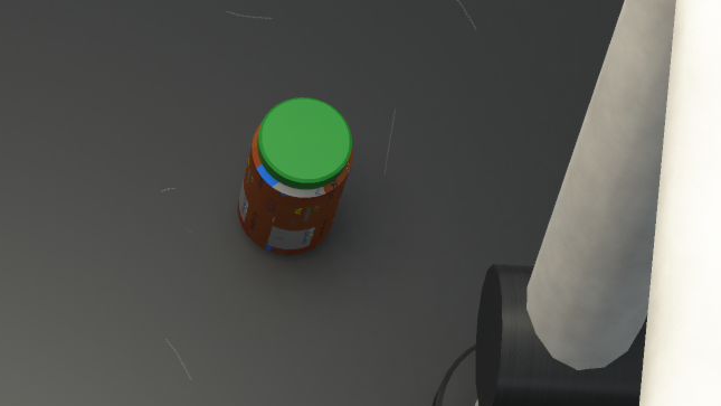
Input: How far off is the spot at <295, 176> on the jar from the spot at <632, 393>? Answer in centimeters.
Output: 28 cm
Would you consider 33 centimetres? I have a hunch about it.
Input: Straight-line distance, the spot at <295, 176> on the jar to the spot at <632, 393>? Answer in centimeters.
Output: 28 cm
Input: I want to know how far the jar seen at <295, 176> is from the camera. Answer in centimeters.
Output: 191 cm
